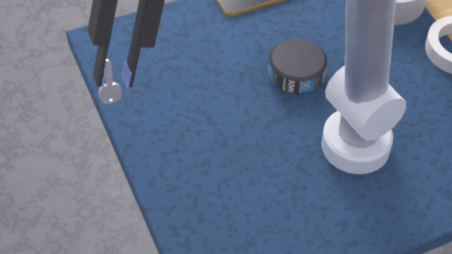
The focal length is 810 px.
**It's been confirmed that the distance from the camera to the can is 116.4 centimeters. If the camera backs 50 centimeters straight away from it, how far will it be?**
166.4 centimeters

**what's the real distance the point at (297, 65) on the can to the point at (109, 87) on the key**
46.2 centimeters

